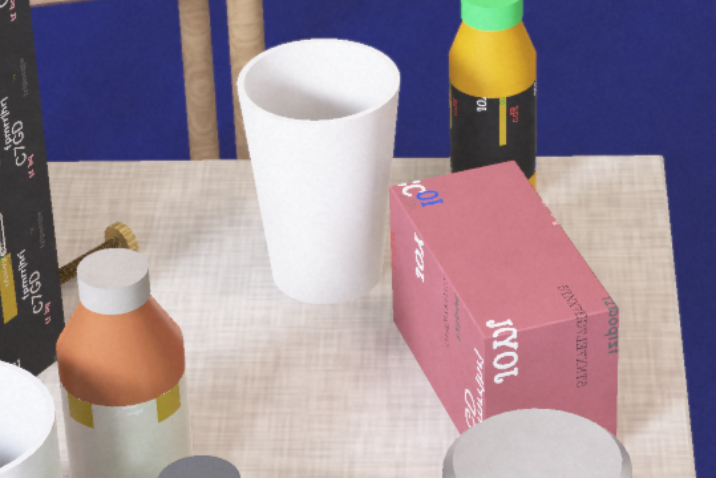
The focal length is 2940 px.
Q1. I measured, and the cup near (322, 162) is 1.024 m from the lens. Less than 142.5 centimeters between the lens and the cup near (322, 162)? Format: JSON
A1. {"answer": true}

